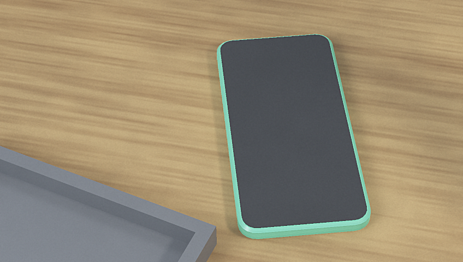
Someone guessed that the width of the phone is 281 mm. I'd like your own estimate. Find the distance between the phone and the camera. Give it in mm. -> 579
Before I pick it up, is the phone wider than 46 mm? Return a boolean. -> true
